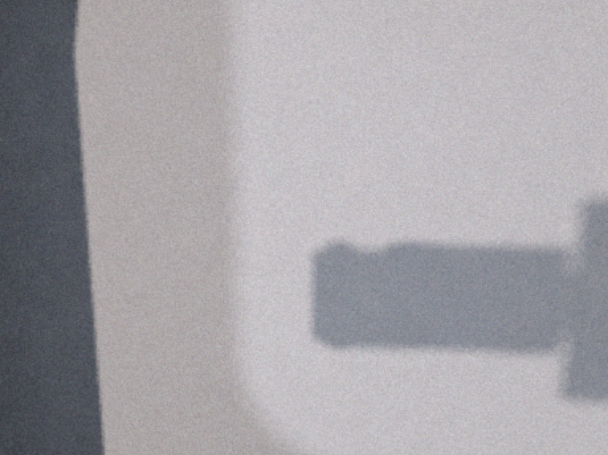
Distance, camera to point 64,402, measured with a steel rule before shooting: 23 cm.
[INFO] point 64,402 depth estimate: 23 cm
